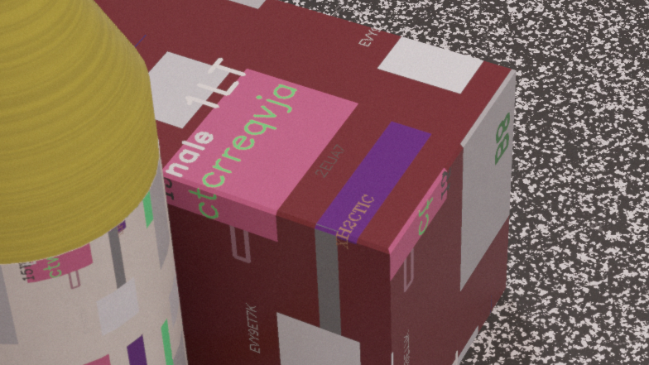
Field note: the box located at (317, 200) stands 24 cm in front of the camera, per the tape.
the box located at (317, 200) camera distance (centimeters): 24
